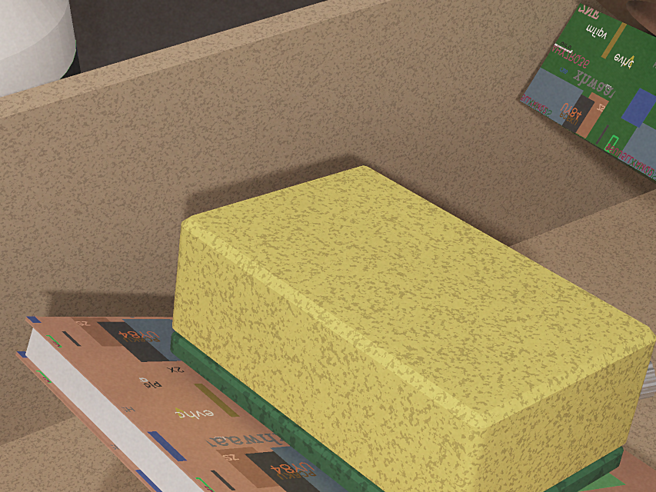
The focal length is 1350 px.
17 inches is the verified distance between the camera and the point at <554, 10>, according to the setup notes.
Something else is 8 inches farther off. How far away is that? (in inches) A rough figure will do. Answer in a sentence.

Going by the figure you gave, it's 25 inches.

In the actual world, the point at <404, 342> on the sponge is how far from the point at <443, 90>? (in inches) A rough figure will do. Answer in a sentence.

I get 6 inches.

